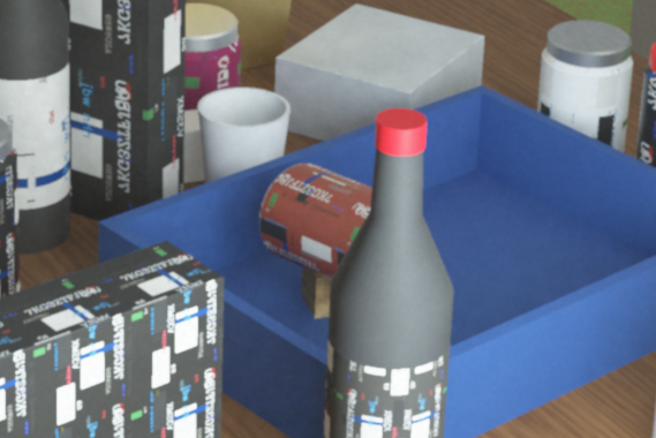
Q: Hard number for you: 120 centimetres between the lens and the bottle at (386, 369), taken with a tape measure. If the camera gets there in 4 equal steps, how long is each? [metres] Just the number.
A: 0.3
